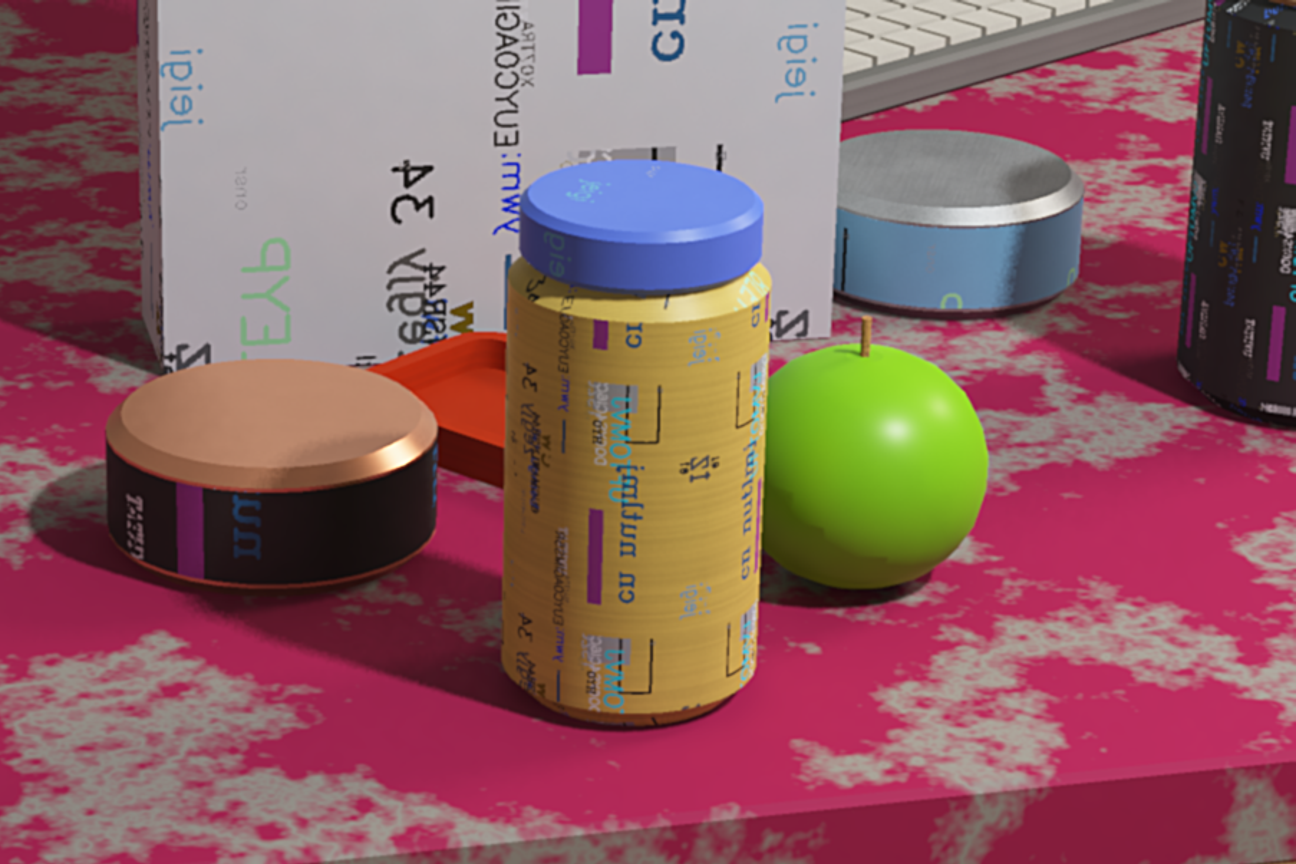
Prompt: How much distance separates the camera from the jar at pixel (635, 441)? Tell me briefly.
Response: 37.9 inches.

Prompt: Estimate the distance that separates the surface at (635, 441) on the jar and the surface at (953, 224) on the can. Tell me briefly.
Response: That's roughly 12.1 inches.

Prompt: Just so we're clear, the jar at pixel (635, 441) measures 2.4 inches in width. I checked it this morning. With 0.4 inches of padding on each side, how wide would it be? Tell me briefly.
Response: That comes to 3.2 inches.

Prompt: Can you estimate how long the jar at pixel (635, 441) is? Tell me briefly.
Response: It's 5.3 inches long.

